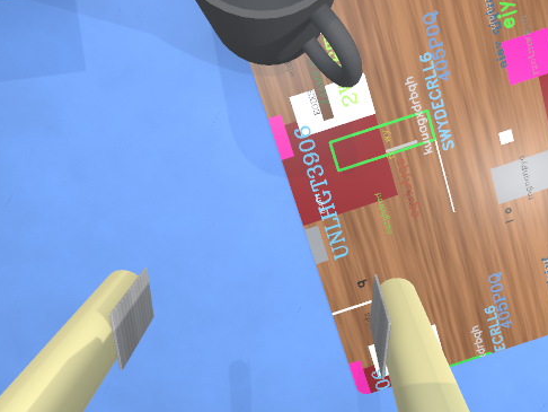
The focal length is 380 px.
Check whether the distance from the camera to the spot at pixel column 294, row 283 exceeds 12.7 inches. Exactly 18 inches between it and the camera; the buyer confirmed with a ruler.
yes
